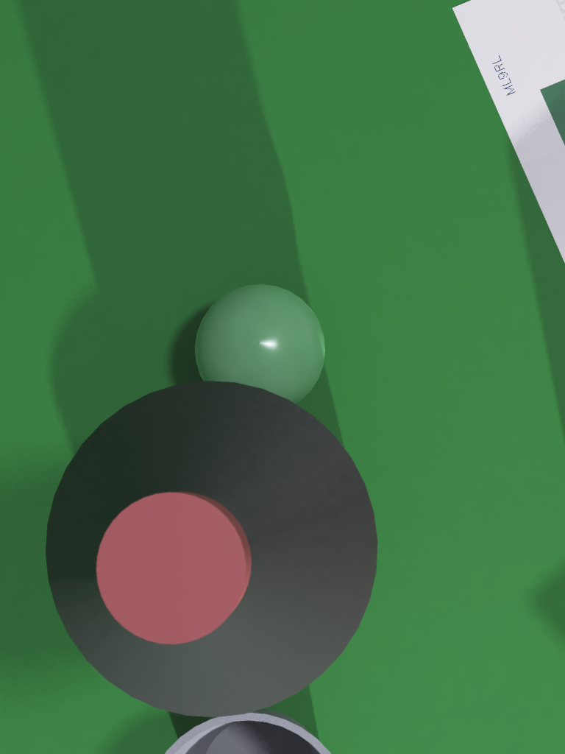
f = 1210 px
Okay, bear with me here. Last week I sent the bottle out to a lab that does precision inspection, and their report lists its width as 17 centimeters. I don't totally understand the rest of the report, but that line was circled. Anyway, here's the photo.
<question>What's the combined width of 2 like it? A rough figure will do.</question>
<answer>34 centimeters</answer>
